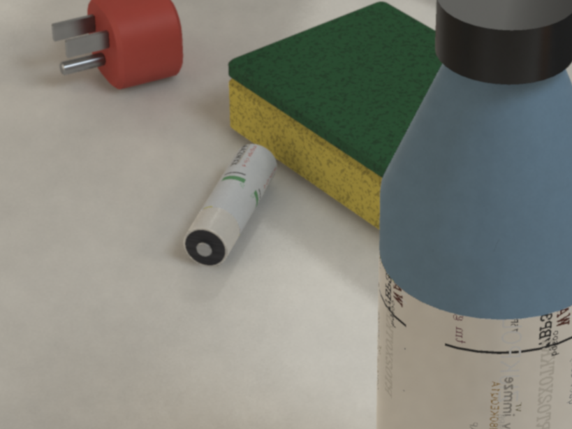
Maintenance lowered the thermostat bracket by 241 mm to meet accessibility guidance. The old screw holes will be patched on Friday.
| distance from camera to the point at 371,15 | 726 mm |
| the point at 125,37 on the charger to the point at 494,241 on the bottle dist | 290 mm |
